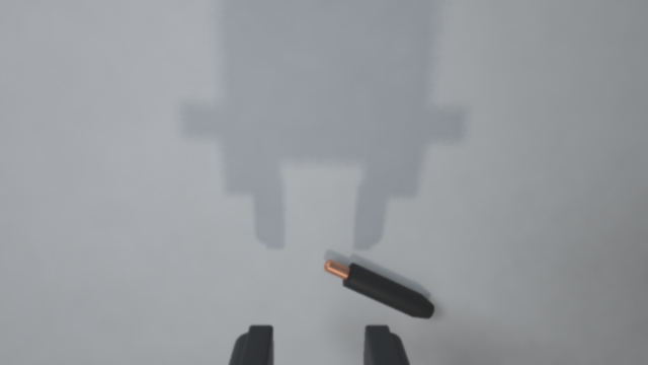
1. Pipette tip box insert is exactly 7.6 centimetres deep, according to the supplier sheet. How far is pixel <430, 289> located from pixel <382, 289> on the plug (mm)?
27mm
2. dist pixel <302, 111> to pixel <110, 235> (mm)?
98mm
